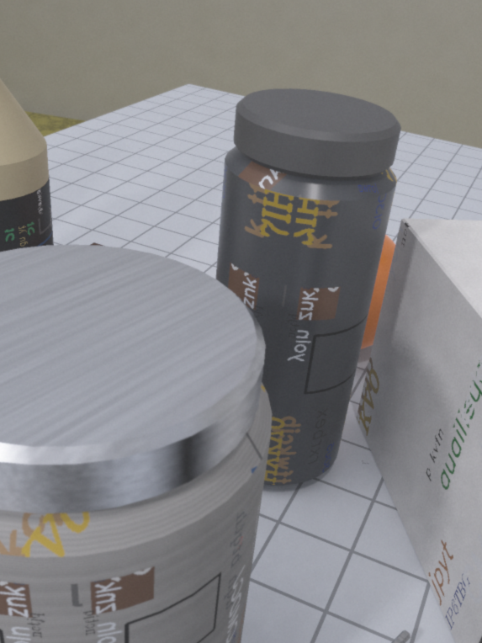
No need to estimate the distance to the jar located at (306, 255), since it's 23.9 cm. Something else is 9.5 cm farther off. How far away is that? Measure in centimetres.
33.4 cm

